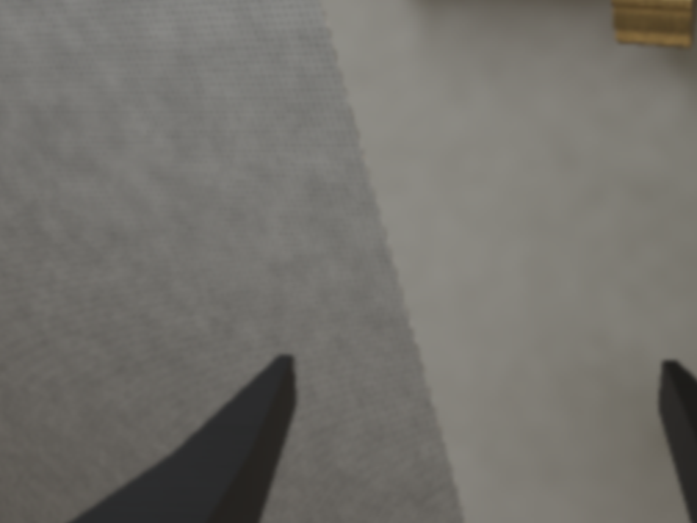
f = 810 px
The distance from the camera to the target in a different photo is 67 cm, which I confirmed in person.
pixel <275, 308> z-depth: 149.4 cm
